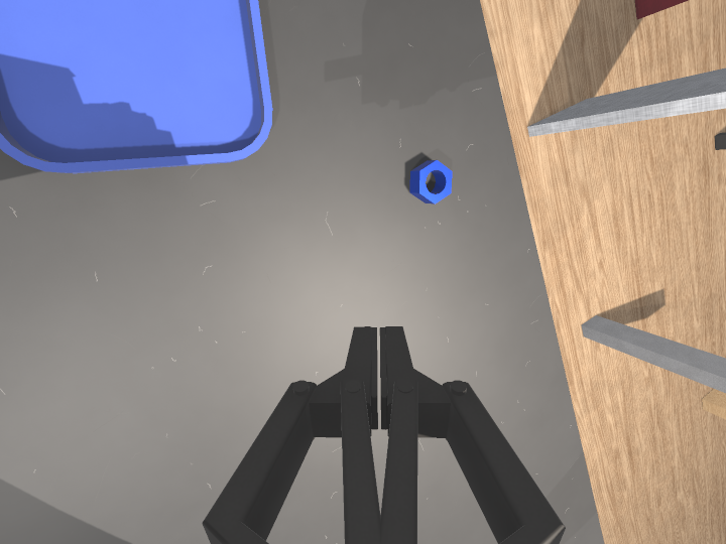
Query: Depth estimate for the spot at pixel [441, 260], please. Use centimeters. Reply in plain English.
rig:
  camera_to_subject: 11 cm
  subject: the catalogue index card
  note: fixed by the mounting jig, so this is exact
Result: Maybe 37 cm.
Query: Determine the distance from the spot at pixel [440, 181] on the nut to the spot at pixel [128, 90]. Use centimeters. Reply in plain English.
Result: Somewhere around 24 cm.
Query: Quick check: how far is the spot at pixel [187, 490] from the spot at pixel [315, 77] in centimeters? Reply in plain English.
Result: ~35 cm
